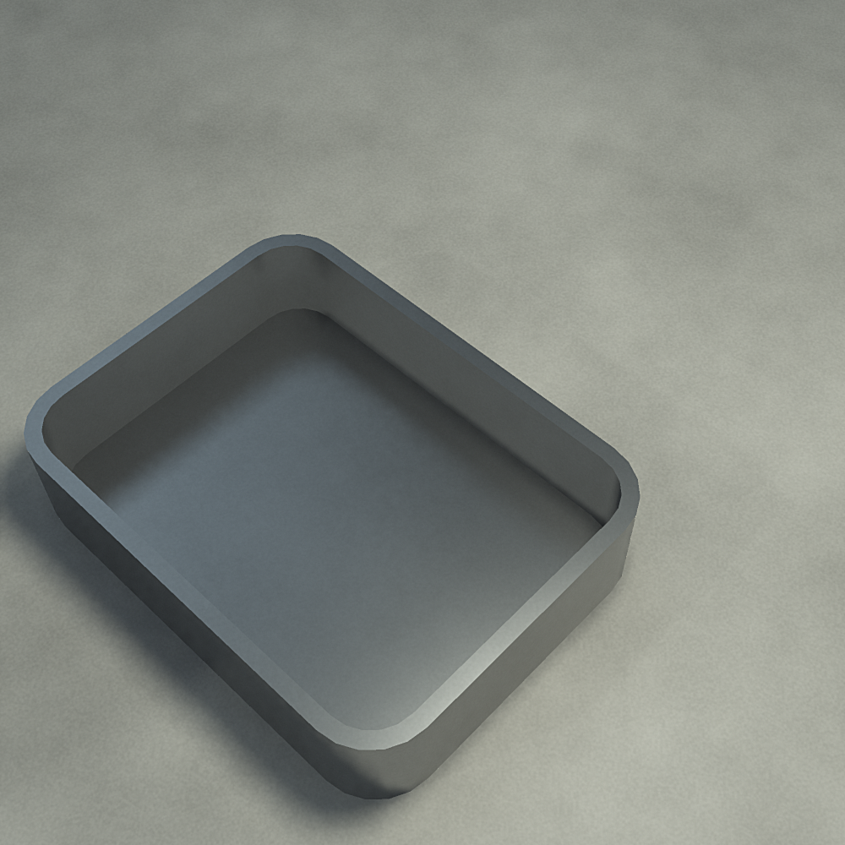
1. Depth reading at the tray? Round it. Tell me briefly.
Roughly 31 cm.
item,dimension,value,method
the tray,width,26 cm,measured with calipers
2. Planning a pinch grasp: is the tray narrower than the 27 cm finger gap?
yes
